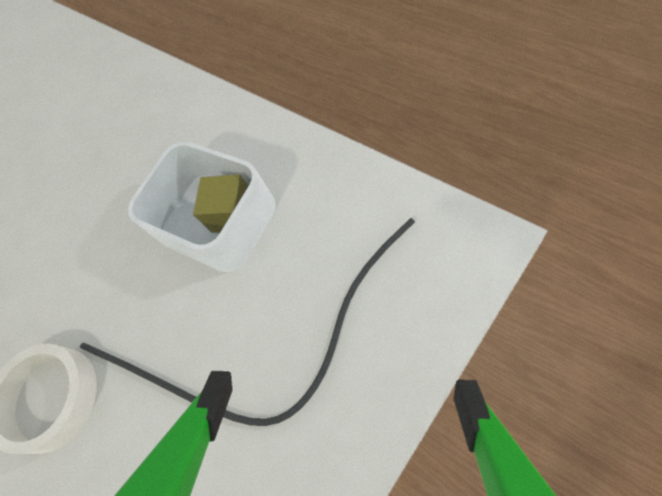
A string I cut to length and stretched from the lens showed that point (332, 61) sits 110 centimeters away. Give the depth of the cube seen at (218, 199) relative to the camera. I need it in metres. about 0.33 m
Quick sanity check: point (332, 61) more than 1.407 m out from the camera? nope
